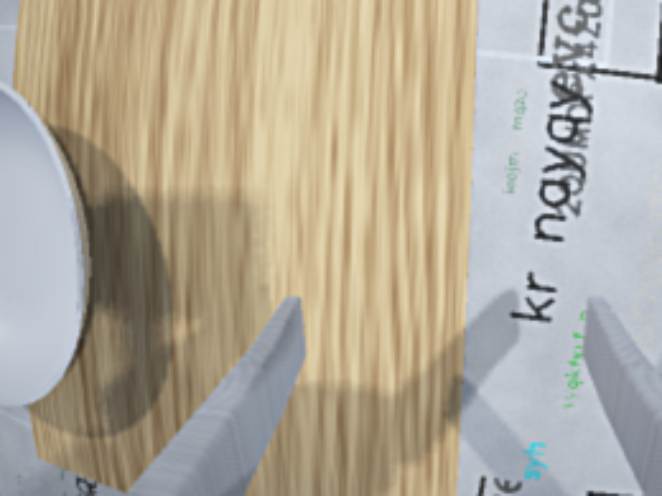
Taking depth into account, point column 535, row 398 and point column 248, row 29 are 16cm apart.
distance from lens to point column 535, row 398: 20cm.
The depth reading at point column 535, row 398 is 20cm.
